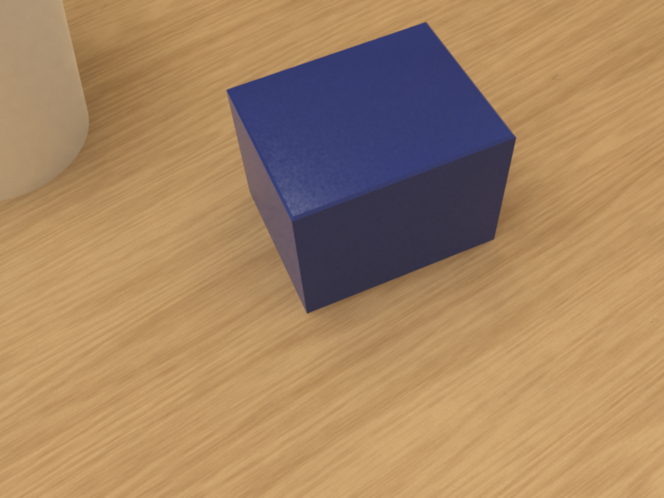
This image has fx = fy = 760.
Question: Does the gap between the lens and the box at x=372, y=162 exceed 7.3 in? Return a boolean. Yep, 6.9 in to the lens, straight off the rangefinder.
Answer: False

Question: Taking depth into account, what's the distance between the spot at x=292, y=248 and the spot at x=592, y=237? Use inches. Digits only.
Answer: 3.4

